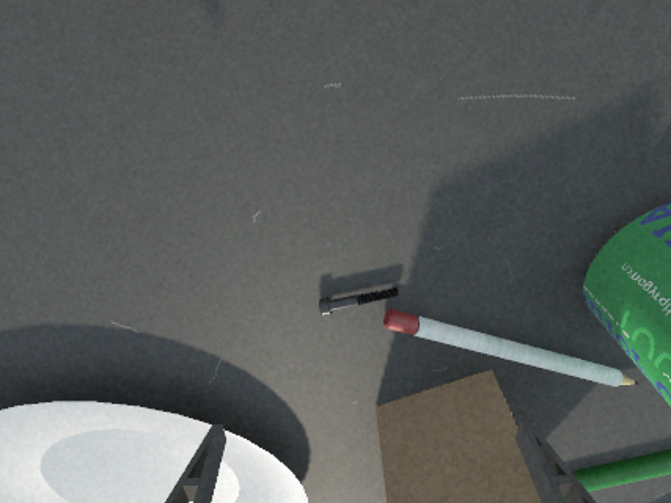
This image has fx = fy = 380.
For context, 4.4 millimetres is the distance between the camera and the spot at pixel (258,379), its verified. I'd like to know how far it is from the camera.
That 4.4 millimetres doesn't fit this picture. I'd estimate 202 millimetres.

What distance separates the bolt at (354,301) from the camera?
Around 165 millimetres.

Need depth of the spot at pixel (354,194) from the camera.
Around 143 millimetres.

